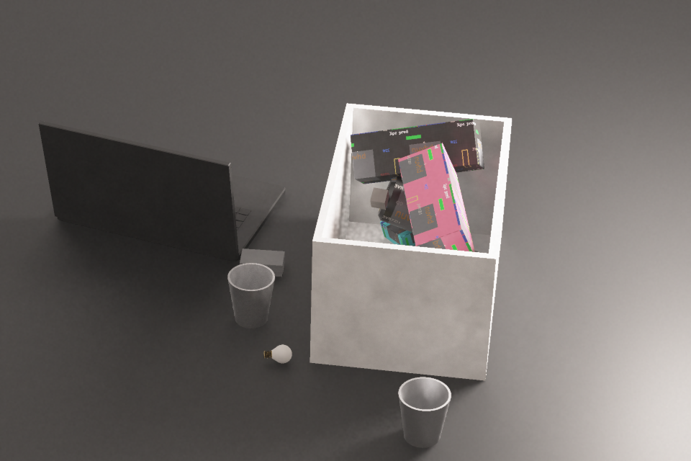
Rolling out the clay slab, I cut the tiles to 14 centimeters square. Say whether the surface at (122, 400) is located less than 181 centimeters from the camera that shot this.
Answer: Nope.
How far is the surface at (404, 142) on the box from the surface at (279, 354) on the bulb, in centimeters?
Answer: 38 centimeters.
